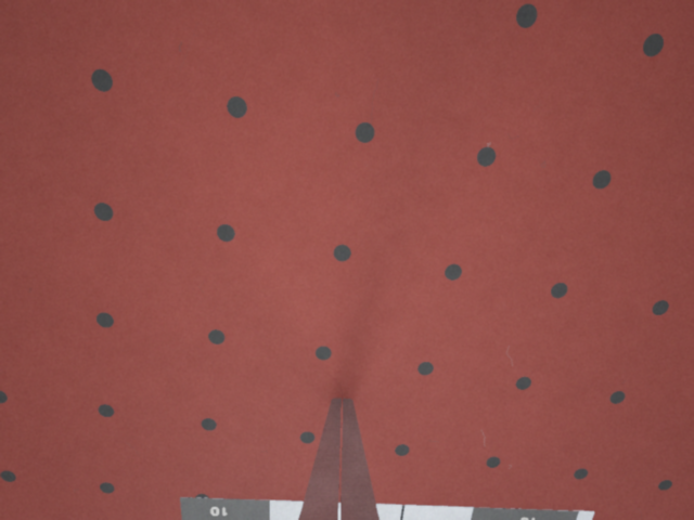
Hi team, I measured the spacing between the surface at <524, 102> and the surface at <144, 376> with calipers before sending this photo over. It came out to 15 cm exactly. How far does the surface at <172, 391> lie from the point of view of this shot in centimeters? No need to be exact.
about 13 cm
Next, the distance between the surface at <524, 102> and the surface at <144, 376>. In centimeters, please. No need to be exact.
15 cm
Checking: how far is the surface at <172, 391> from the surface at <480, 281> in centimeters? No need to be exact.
about 11 cm
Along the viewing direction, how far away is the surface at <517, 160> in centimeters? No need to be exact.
about 11 cm
